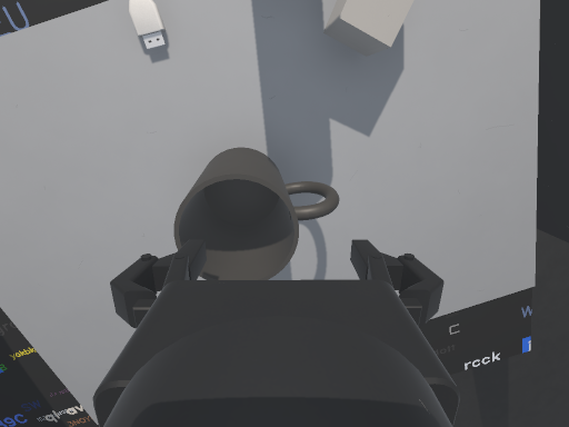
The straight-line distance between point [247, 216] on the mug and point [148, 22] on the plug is 16.8 cm.
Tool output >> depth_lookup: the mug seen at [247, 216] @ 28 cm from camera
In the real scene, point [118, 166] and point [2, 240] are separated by 12.8 cm, point to point.
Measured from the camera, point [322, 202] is 19.9 cm away.
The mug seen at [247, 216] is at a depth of 28 cm.
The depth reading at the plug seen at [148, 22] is 21.5 cm.
